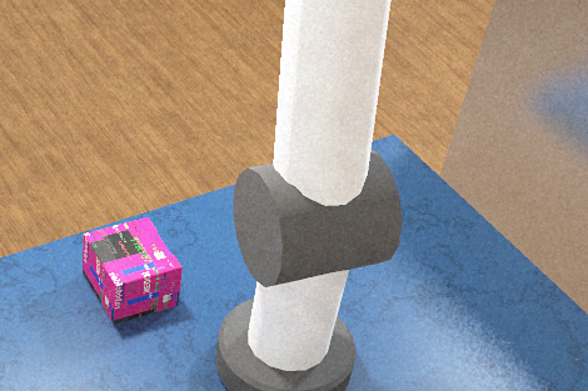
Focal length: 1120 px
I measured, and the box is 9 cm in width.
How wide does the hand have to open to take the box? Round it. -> 9 cm
